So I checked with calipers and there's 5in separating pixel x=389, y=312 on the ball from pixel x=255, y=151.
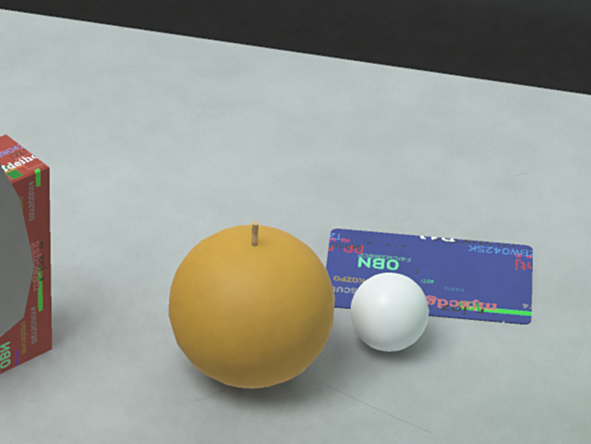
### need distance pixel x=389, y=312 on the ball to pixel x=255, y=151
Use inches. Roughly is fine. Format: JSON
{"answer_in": 5}

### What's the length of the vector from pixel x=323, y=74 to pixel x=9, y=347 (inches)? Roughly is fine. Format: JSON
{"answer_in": 8}

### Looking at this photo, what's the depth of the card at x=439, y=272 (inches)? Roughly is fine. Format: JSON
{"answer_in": 34}

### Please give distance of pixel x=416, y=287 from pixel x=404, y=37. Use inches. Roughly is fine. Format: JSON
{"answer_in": 12}

